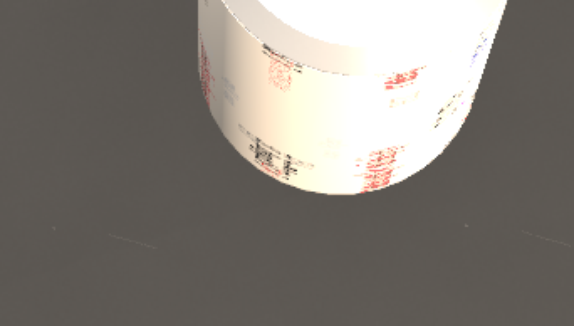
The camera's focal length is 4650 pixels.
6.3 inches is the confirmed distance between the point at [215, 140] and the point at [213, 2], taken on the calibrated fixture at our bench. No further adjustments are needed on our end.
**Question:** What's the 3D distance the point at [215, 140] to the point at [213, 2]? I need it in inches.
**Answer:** 6.3 inches

